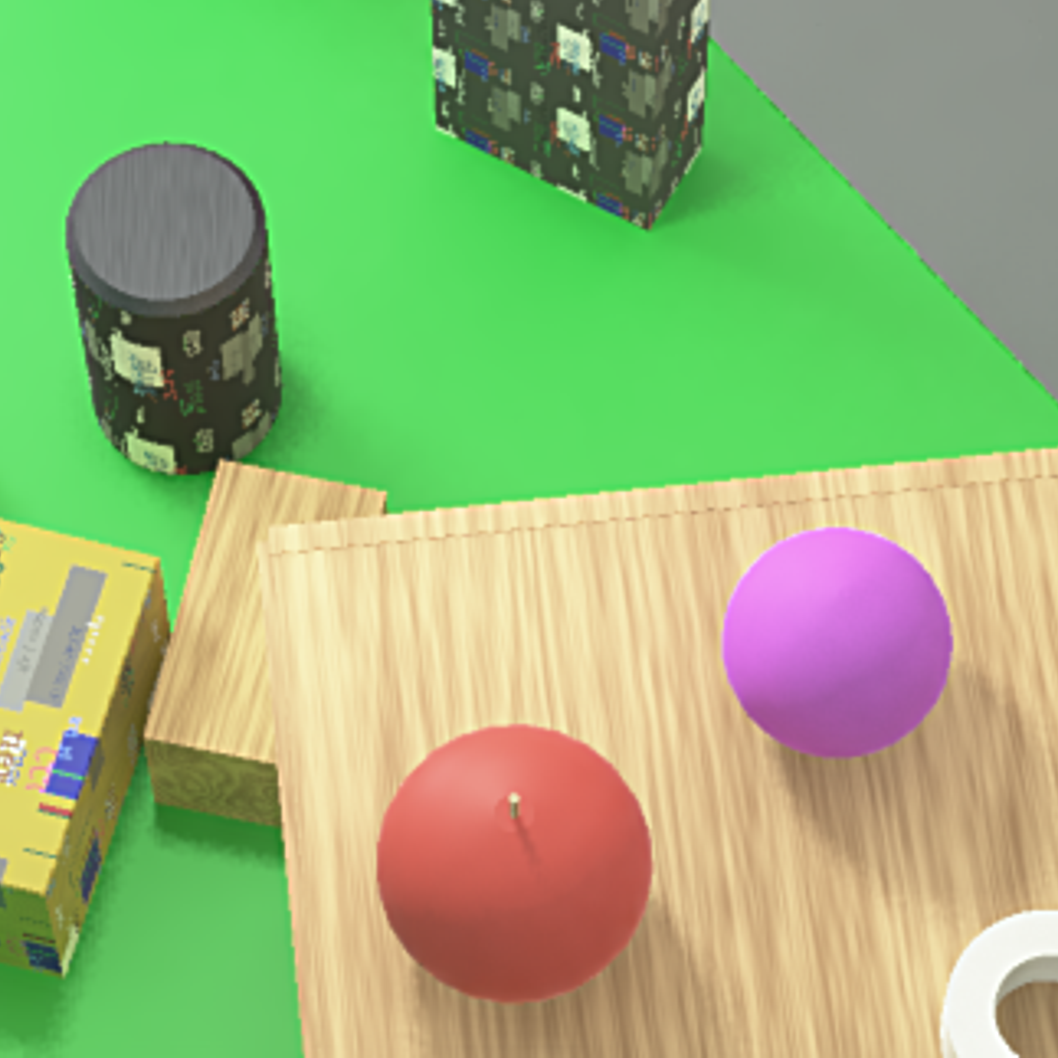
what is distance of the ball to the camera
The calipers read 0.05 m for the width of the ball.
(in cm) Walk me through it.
Actual size = 5.0 cm (given)
Endpoints: (725, 642), (951, 642)
Size in the image = 951 - 725 = 226 px
Focal length: about 4870 px
Distance from the camera = focal length * actual size / size in the image = 4870 * 5.0 / 226 = 107.7 cm
